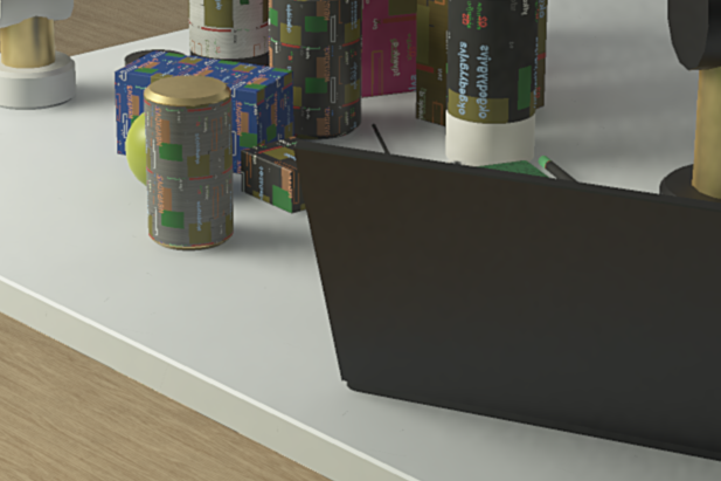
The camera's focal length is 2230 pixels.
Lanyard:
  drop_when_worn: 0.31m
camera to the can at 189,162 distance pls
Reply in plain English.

1.68m or so.

